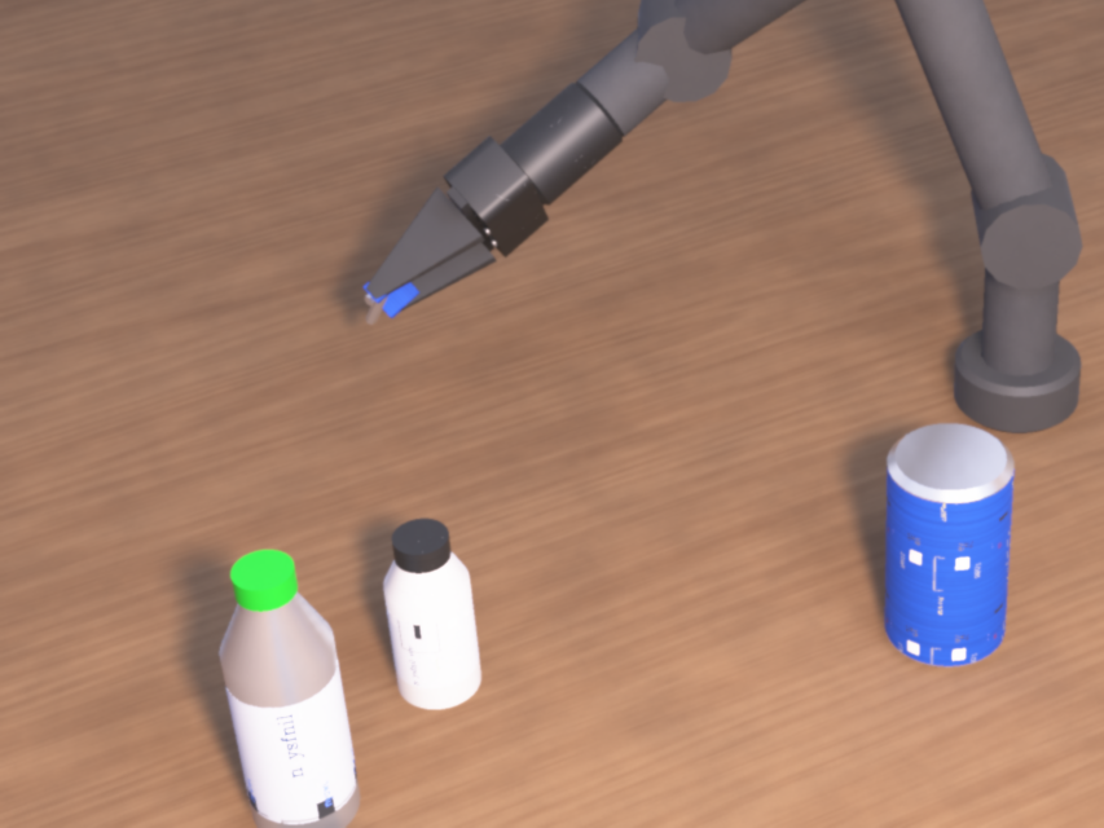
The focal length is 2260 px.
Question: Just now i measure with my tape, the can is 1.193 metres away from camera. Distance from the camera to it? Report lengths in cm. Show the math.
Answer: Distance from the camera = 119.3 cm (given)
No estimate is needed, so the answer is 119.3 cm.
